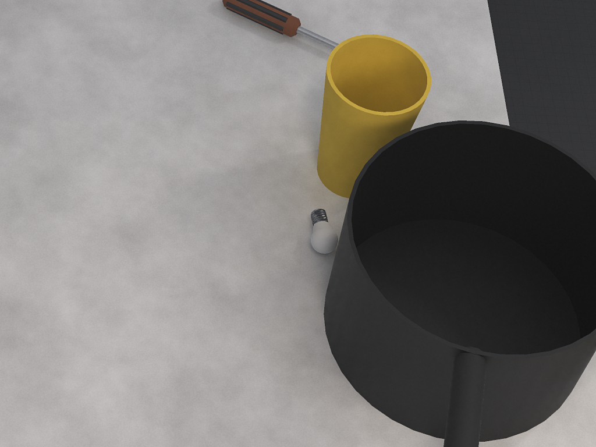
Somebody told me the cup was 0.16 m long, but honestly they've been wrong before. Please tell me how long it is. 0.13 m, roughly.
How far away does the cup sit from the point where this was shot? It's 1.35 m away.
